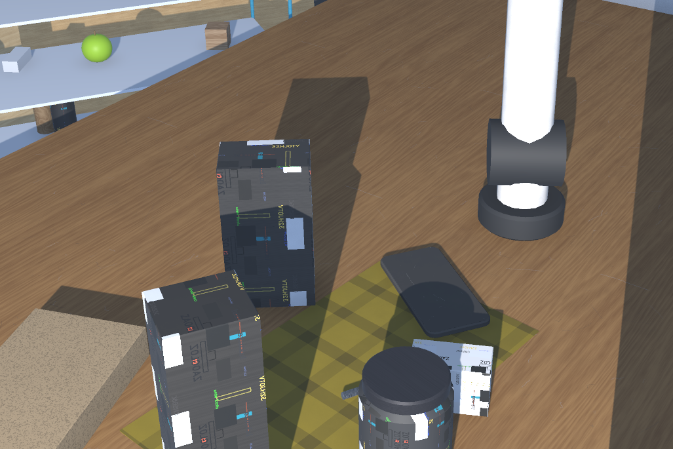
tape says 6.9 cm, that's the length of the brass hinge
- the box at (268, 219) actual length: 19.1 cm
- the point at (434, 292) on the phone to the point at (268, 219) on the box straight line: 21.3 cm
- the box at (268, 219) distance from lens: 112.4 cm
